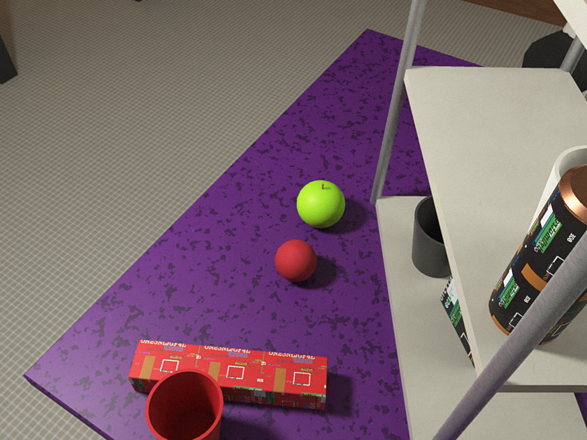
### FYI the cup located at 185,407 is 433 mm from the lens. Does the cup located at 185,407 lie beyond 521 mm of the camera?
No

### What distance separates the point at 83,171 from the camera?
1447 mm from the camera.

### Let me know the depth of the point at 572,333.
That's 299 mm.

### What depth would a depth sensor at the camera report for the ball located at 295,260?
505 mm.

